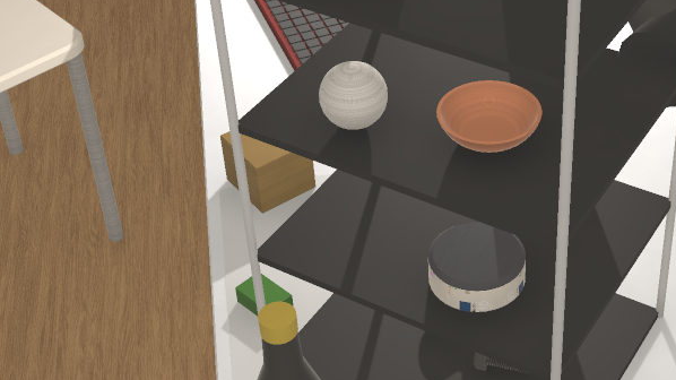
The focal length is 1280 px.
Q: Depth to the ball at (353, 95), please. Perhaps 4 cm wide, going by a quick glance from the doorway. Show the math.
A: Physical size ~ 5.5 cm
Edge pixels: (319, 95), (387, 95)
Size in the image = 387 - 319 = 68 px
Depth = focal length * physical size / size in the image = 1280 * 5.5 / 68 = 103.5 cm
